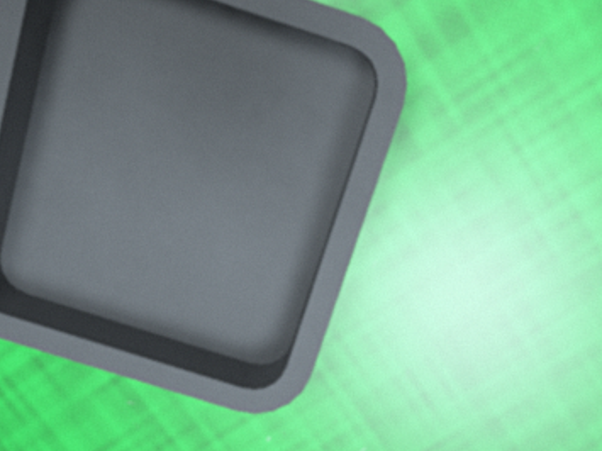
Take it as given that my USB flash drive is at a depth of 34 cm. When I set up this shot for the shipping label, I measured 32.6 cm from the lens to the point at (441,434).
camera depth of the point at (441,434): 32.6 cm
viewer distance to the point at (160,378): 29.4 cm
